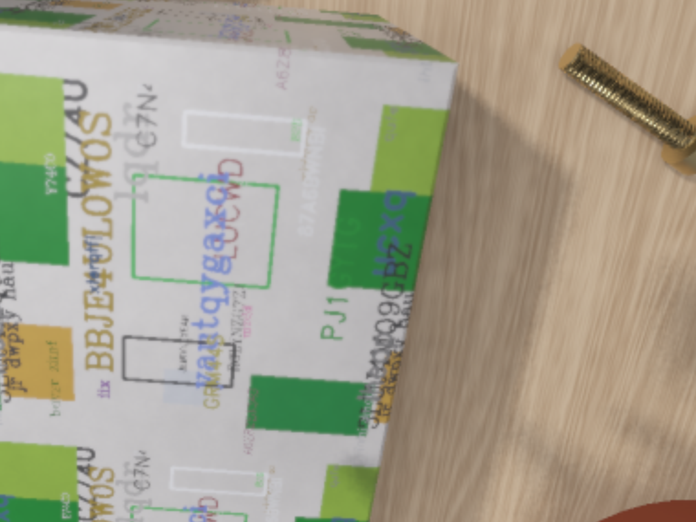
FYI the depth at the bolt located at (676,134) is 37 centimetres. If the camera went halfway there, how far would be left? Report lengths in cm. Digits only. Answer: 18.5
